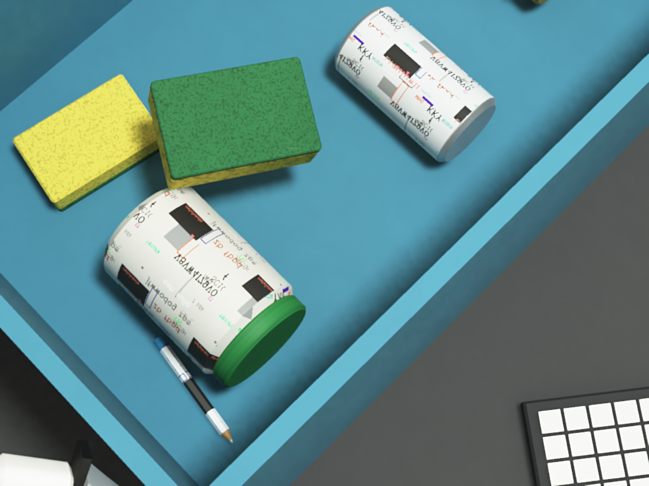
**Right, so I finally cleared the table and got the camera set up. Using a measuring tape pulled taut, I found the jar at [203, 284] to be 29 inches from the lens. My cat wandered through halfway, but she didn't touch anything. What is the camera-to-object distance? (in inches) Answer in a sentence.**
It's 29 inches.

